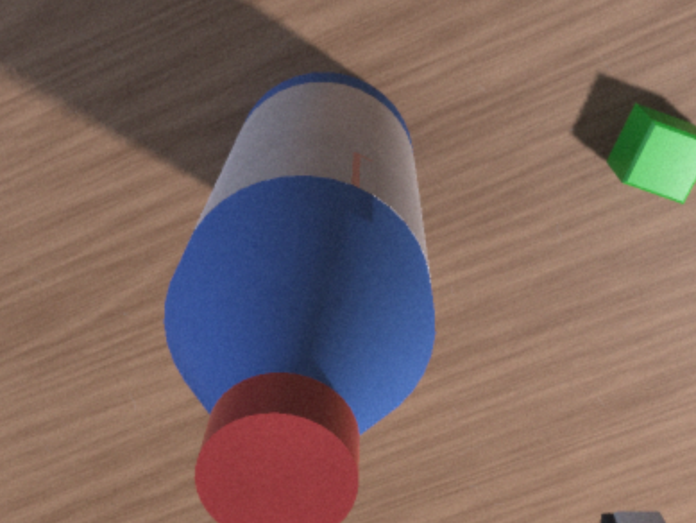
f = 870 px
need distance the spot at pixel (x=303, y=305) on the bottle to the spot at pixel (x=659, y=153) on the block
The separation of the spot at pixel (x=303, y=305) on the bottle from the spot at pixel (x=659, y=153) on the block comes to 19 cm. You said it's 19 cm.
